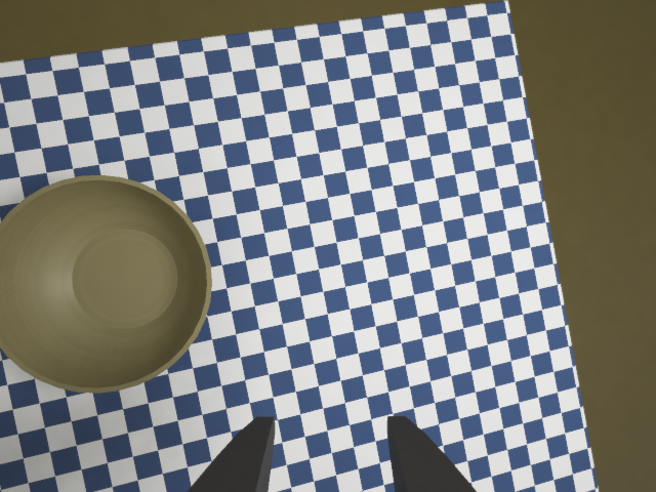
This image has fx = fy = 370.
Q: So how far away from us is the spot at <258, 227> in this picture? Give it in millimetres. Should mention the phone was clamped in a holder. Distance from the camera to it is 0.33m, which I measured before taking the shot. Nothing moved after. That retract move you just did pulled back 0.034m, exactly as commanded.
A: 330
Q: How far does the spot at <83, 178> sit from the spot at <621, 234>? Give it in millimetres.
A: 1940
